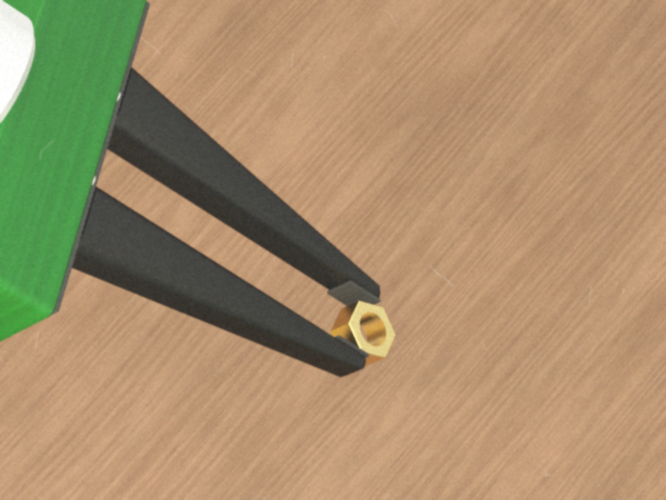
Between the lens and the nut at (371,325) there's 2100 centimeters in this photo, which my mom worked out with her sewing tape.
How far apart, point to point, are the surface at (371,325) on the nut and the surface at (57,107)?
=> roughly 15.3 centimeters
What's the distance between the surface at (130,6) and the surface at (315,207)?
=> roughly 26.7 centimeters
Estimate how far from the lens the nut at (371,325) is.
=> It looks closer to 82.3 centimeters, so I'd double-check that 2100 centimeters.
